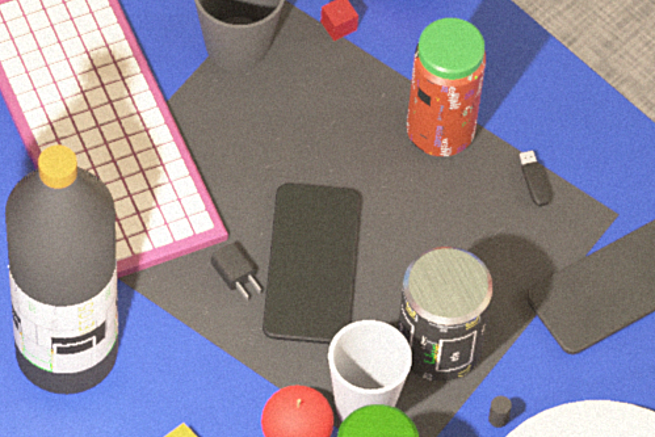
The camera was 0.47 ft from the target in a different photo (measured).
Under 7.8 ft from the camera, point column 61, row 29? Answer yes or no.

No.

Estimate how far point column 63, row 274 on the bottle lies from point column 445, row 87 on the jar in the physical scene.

1.3 ft.

